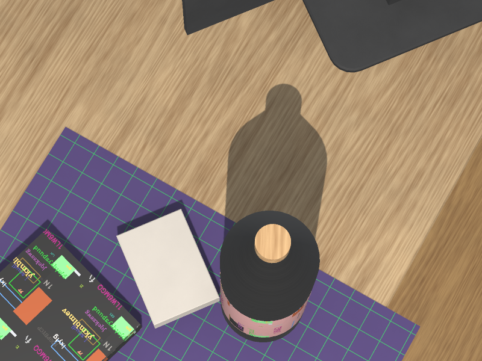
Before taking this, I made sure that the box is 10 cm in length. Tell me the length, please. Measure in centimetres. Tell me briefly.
10 cm.

